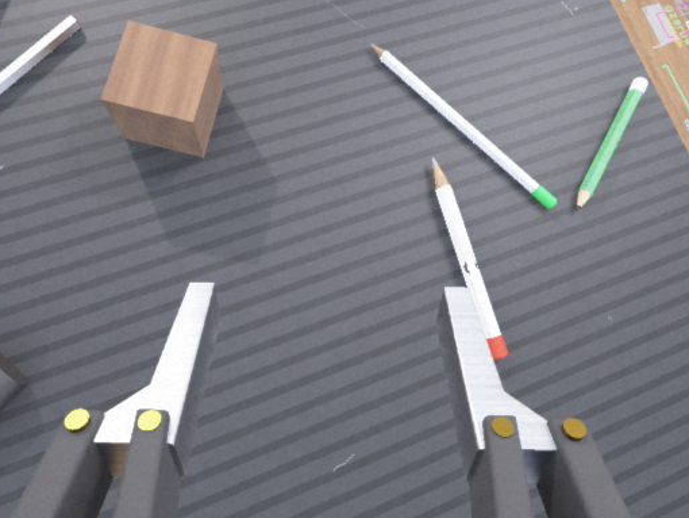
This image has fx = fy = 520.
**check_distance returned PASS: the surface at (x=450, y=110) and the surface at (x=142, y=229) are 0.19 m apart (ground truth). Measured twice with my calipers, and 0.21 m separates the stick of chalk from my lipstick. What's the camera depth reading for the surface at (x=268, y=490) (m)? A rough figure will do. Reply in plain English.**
Along the camera's viewing axis, the surface at (x=268, y=490) is 0.26 m out.

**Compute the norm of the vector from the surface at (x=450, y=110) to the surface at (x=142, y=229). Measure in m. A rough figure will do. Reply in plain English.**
In the real scene, the surface at (x=450, y=110) and the surface at (x=142, y=229) are separated by 0.19 m, point to point.

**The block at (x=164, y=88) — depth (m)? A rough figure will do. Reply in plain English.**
Measured from the camera, the block at (x=164, y=88) is 0.25 m away.

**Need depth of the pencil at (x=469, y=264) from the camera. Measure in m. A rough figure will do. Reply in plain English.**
Along the camera's viewing axis, the pencil at (x=469, y=264) is 0.29 m out.

